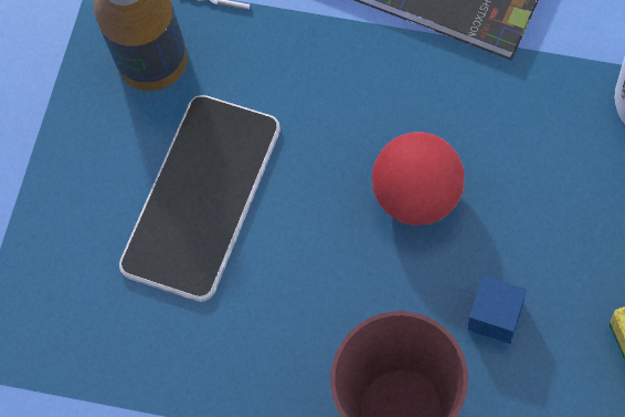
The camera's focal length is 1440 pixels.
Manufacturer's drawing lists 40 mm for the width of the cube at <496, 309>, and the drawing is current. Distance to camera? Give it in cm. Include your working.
True span = 4.0 cm (as stated)
Endpoints: (473, 302), (518, 316)
Apparent span = sqrt((518 - 473)^2 + (316 - 302)^2) = 47 px
Depth = focal length * true span / apparent span = 1440 * 4.0 / 47 = 122.6 cm
